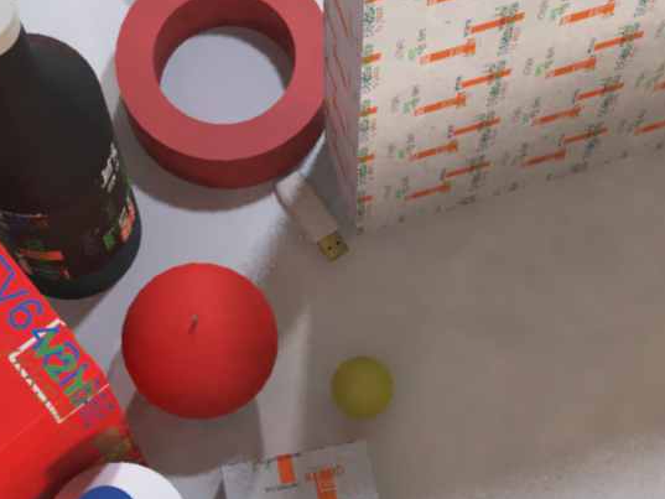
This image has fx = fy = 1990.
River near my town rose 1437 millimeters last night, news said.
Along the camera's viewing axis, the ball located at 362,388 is 1016 millimeters out.
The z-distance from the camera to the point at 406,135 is 940 millimeters.
